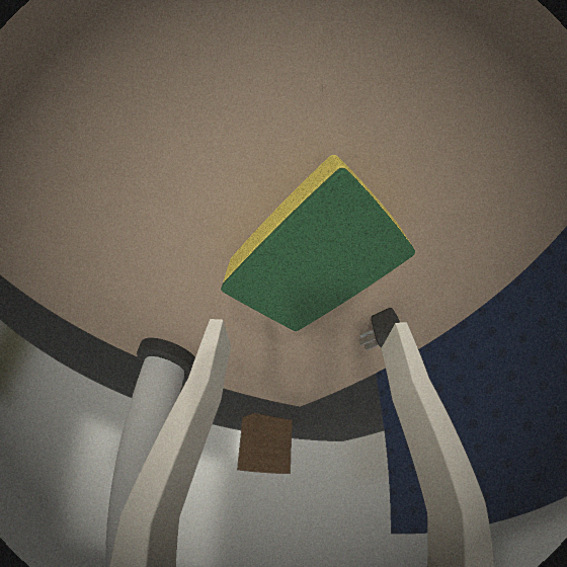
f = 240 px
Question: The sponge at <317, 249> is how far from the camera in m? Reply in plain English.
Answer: Looks like 0.13 metres.

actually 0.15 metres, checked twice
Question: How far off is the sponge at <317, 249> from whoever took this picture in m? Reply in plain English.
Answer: 0.15 metres.

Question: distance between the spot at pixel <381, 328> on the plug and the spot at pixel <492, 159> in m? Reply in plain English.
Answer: 0.2 metres

